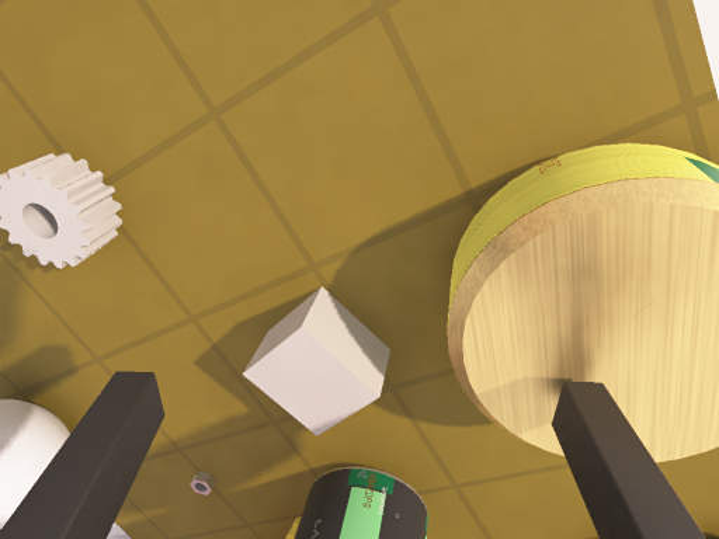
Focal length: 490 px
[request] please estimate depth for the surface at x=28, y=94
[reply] 6.1 in
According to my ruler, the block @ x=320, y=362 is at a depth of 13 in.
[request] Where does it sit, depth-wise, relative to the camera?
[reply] 13 in
